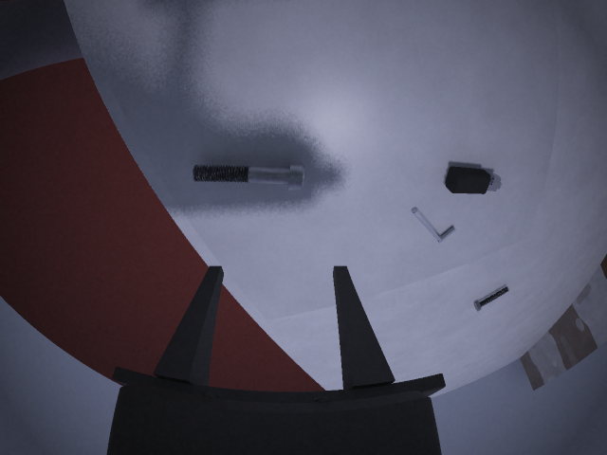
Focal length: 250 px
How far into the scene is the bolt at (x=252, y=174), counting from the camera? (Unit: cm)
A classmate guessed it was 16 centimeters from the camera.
13.2
